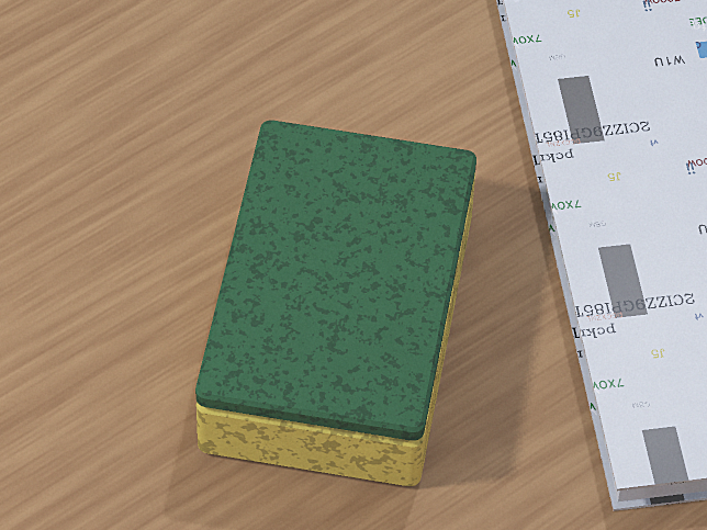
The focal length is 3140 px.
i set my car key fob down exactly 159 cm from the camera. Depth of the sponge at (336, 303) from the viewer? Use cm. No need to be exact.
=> 81 cm
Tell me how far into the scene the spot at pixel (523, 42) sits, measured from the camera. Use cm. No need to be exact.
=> 88 cm
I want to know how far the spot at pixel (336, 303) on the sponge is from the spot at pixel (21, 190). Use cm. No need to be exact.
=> 11 cm
